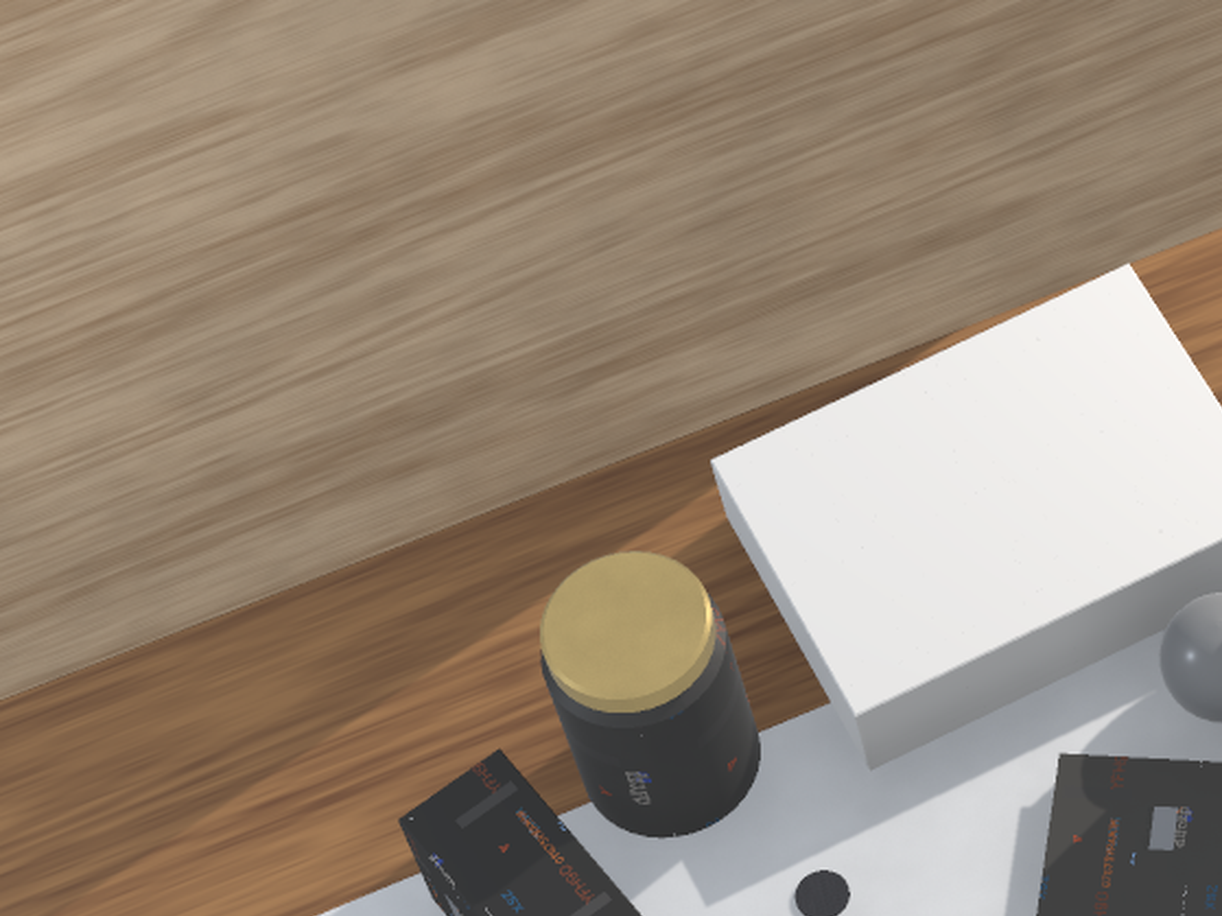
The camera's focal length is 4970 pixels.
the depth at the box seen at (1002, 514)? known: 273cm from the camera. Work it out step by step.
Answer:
Depth = 273.0 cm (your figure)
Answer: 273.0 cm
